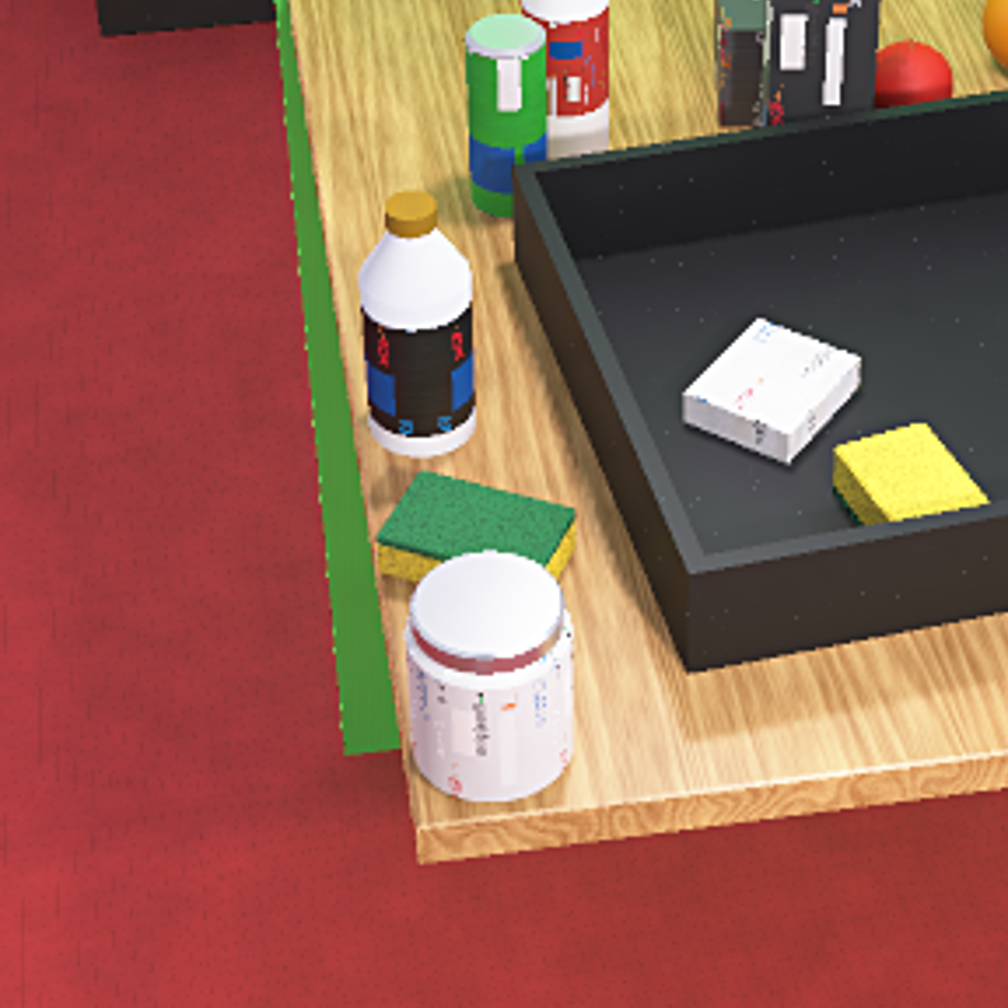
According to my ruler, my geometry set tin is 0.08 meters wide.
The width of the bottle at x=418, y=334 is 0.06 meters.
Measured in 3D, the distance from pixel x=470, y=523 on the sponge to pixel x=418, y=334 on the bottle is 0.12 meters.
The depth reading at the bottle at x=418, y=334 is 1.52 meters.
